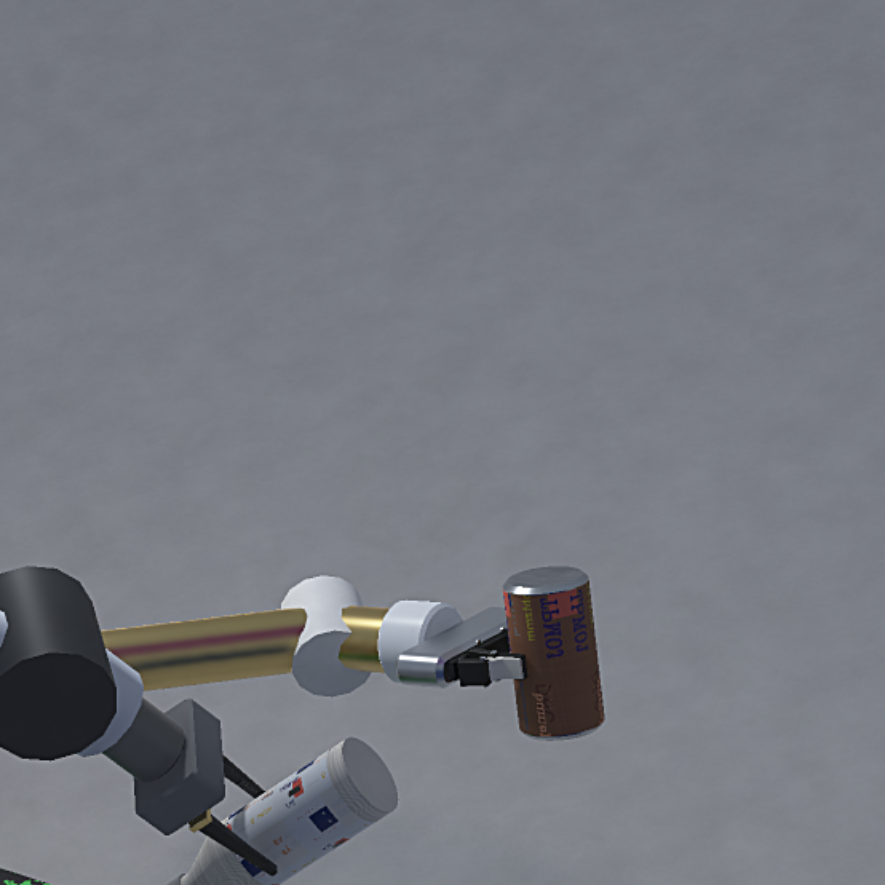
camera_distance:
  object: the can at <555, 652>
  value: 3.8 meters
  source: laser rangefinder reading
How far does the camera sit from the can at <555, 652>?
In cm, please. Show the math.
Distance from the camera ~ 380.0 cm, as given
So the depth is 380.0 cm.
